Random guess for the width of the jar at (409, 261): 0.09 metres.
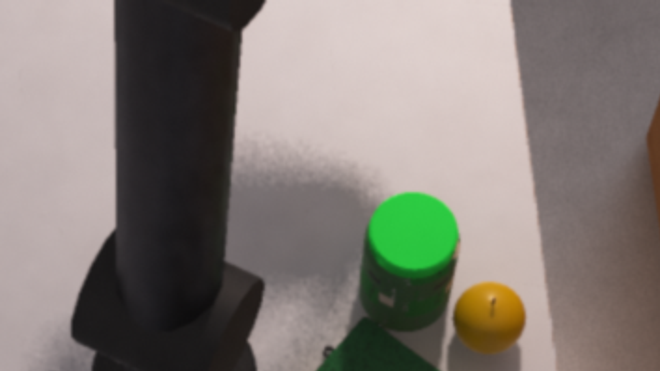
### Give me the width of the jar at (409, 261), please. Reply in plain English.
For the jar at (409, 261), the width is 0.08 metres.

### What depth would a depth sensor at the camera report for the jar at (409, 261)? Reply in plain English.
The camera depth at the jar at (409, 261) is 1.68 metres.

